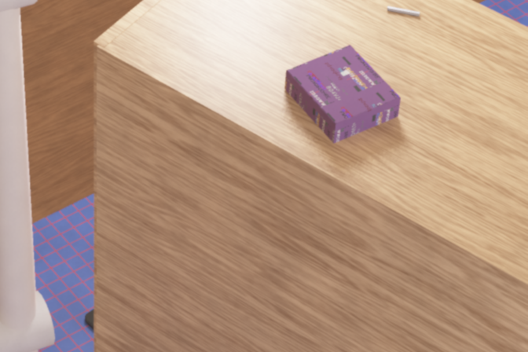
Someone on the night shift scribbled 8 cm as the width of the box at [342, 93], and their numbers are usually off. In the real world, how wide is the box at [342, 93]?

about 9 cm

